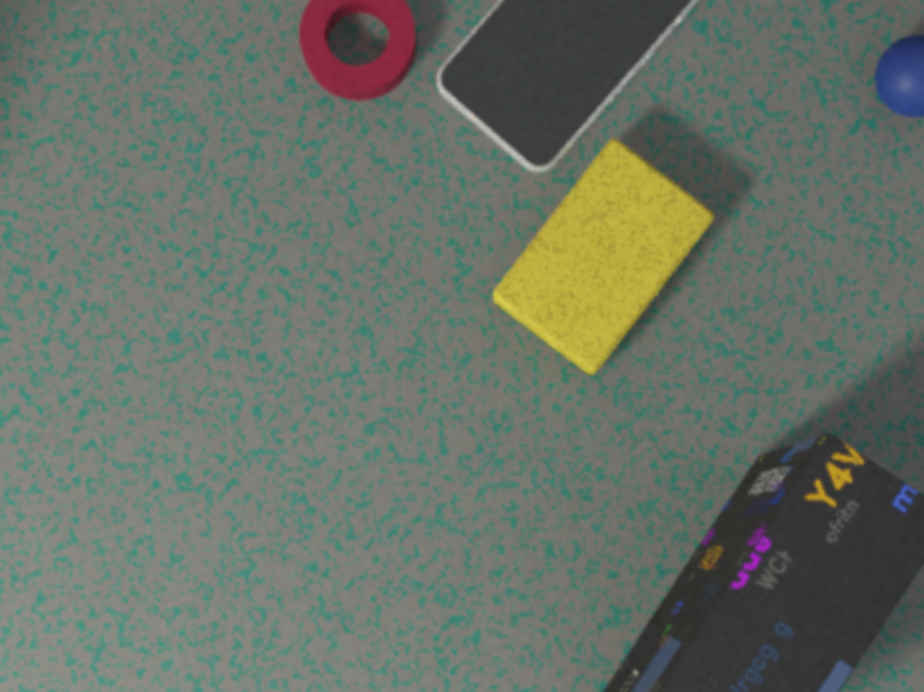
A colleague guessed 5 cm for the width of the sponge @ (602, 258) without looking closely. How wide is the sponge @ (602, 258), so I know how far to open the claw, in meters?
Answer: 0.063
